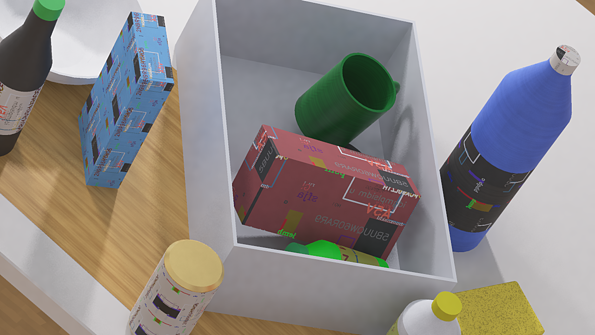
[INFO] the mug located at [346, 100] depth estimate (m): 2.64
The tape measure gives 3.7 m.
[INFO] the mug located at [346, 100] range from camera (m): 3.7
